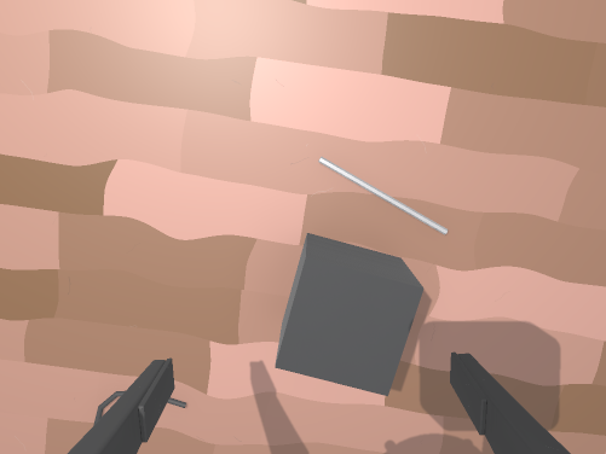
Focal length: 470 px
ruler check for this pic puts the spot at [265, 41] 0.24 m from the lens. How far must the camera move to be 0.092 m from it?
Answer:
That would be 0.148 m.
